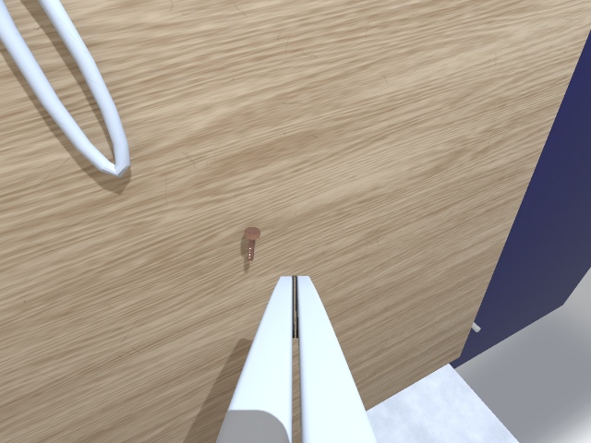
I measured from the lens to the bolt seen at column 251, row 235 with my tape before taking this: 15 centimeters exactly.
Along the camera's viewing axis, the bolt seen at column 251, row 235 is 15 centimeters out.
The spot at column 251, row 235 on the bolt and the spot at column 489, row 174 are 22 centimeters apart.
